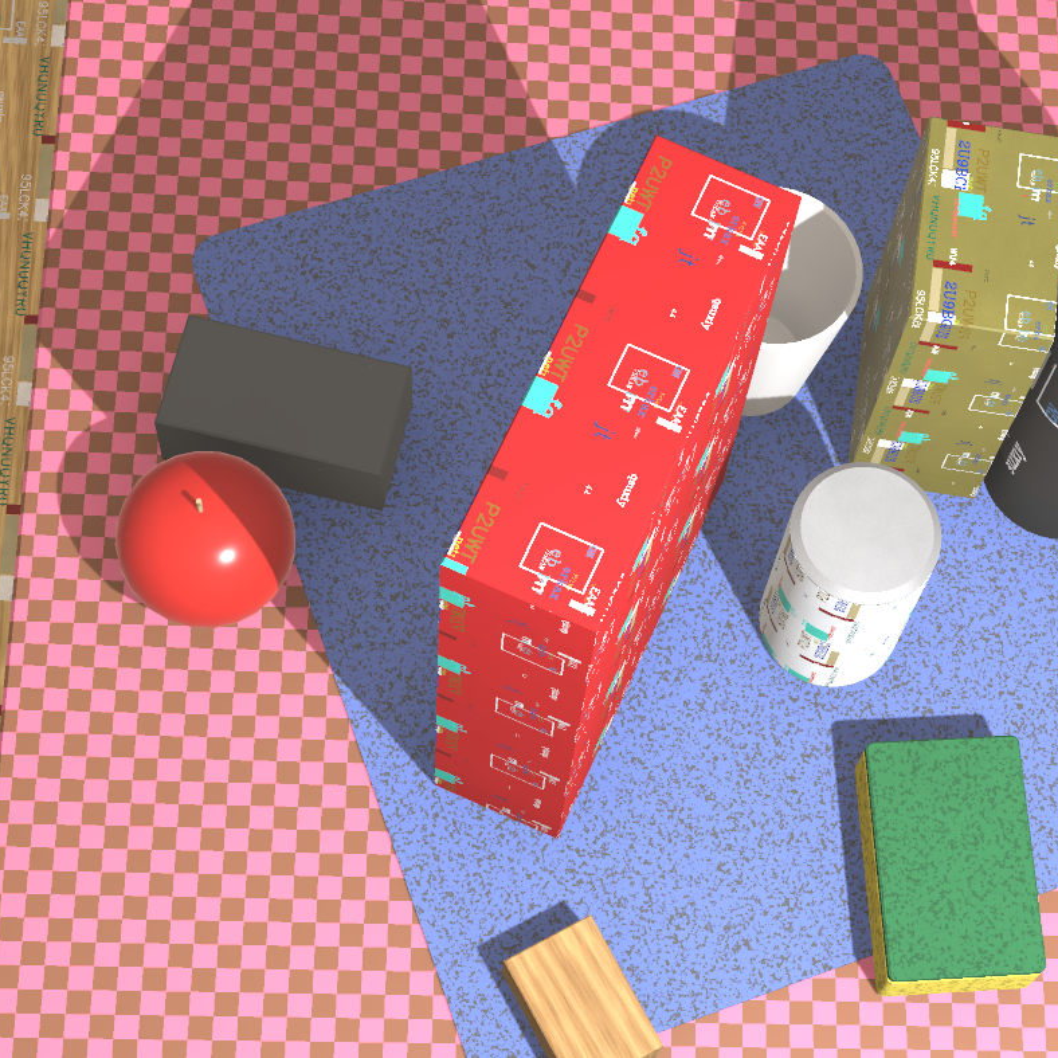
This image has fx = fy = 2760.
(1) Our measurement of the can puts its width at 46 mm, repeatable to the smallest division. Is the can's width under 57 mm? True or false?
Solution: True.
